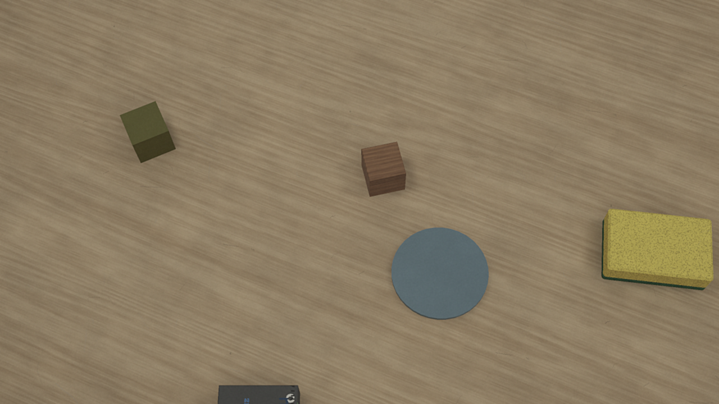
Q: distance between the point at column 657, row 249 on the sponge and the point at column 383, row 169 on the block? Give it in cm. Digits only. 25.5
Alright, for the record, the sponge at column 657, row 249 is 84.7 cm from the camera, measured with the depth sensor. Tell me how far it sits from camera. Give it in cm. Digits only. 84.7
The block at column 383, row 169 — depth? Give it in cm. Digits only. 87.6
